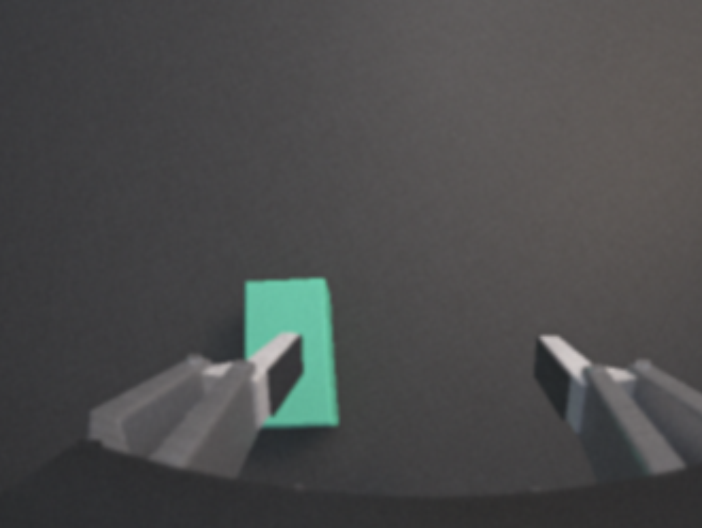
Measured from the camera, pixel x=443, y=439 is 8 in away.
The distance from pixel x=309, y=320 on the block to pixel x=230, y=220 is 3 in.
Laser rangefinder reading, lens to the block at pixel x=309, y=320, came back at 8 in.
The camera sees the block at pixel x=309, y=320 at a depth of 8 in.
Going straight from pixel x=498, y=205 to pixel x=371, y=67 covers 5 in.
